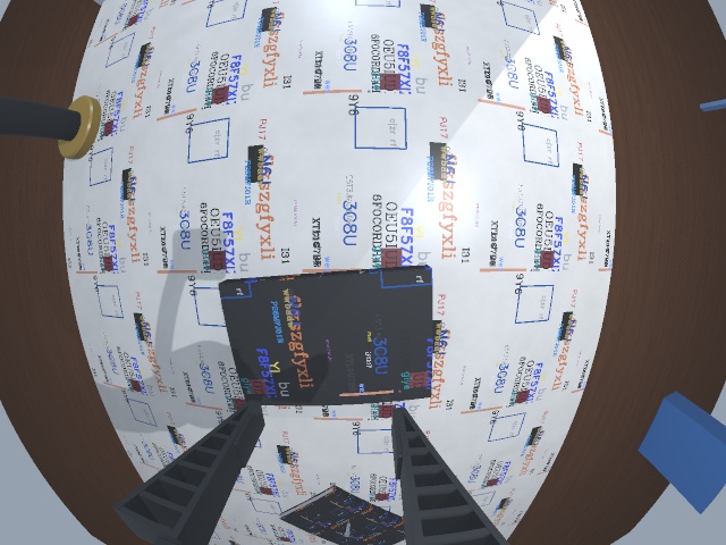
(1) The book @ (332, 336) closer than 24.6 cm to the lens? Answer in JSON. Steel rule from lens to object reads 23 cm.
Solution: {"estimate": true}
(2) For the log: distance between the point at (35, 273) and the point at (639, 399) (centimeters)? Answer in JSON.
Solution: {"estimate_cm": 333.3}
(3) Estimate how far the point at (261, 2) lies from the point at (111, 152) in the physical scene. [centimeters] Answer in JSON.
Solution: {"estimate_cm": 21.8}
